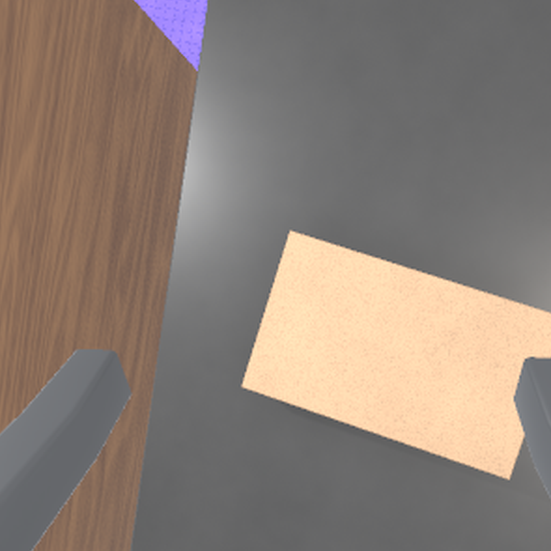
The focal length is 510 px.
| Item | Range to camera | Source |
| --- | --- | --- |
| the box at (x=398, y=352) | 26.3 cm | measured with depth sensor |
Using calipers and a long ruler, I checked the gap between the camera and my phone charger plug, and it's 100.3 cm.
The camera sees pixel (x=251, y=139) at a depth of 32.4 cm.
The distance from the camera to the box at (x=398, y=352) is 26.3 cm.
